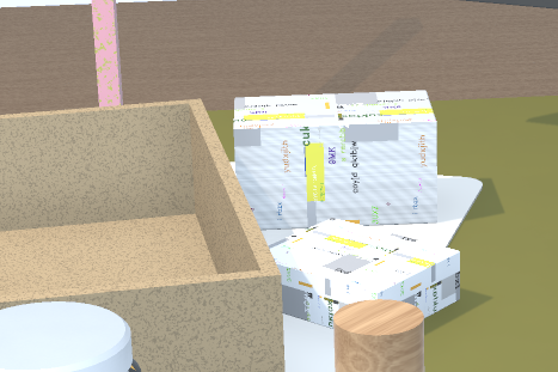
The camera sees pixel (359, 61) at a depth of 473 cm.
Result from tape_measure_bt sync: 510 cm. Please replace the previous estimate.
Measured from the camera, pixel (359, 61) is 510 cm away.
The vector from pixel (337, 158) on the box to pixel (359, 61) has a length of 395 cm.
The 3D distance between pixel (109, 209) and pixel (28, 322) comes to 43 cm.
